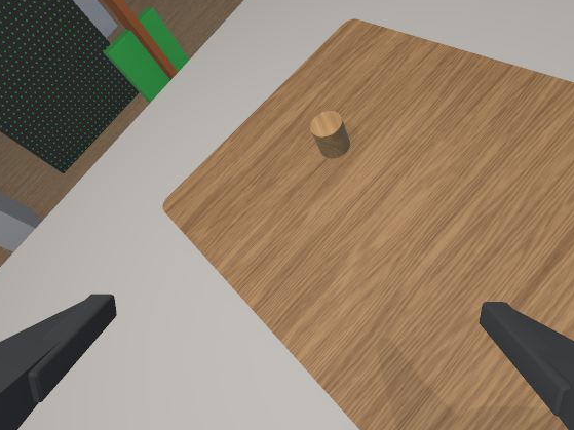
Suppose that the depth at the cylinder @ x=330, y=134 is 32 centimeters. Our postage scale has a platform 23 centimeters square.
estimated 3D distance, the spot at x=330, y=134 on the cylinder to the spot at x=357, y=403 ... 20 centimeters.
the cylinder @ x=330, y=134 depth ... 32 centimeters.
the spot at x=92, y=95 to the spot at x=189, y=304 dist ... 176 centimeters.
